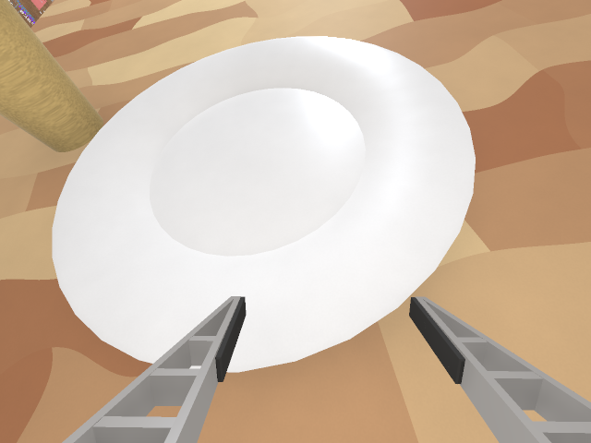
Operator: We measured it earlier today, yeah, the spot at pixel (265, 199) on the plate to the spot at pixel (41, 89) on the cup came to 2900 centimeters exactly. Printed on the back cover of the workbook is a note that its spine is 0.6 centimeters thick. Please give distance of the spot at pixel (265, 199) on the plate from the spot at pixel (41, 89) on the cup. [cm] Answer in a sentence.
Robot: Roughly 18.4 centimeters. The 2900 centimeters figure must have the wrong number or unit.
